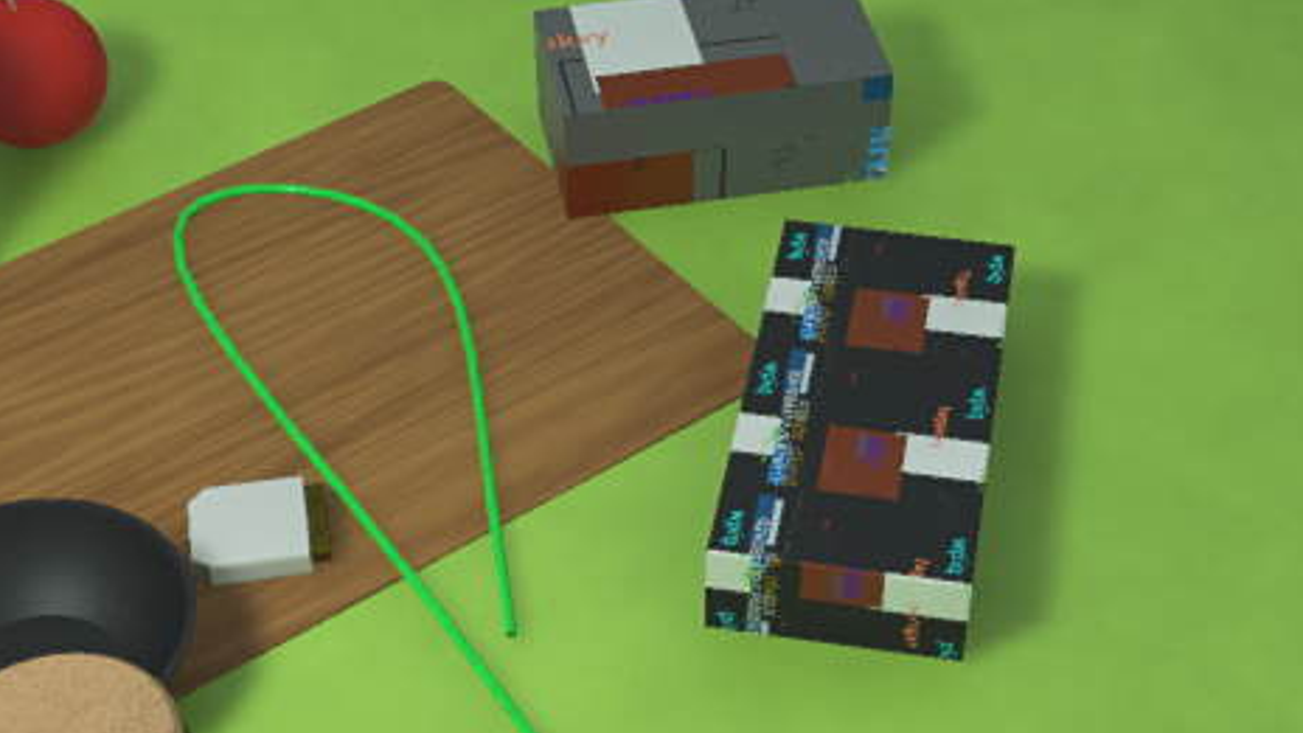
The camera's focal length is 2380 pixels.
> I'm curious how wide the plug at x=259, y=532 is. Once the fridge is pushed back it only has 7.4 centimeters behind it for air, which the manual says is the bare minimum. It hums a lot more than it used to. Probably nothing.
Roughly 4.7 centimeters
